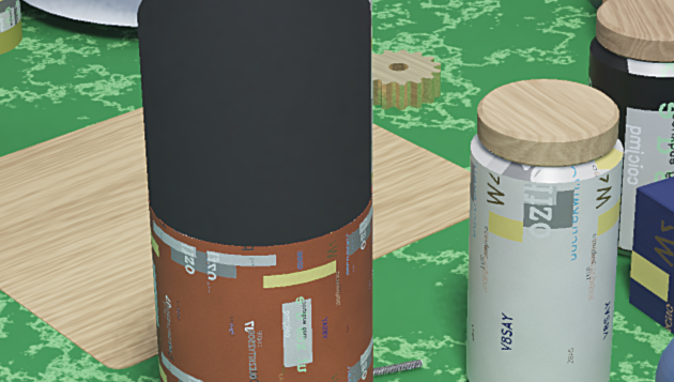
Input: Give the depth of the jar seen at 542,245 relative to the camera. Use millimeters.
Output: 864 millimeters
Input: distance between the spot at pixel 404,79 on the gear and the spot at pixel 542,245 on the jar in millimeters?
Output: 352 millimeters
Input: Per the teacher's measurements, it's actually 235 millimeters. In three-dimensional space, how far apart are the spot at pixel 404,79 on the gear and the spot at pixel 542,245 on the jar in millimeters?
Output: 235 millimeters
